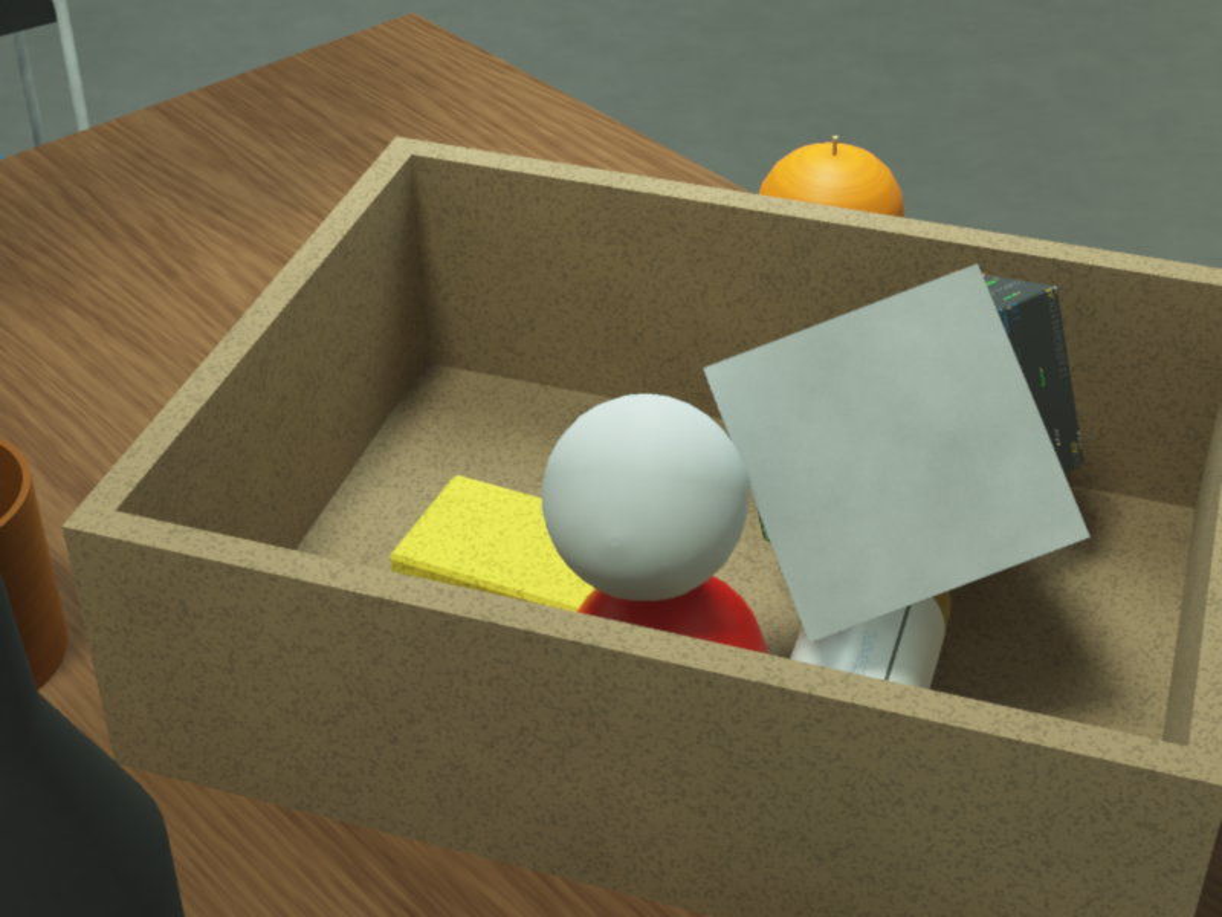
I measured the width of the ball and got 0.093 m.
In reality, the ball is 0.093 m wide.
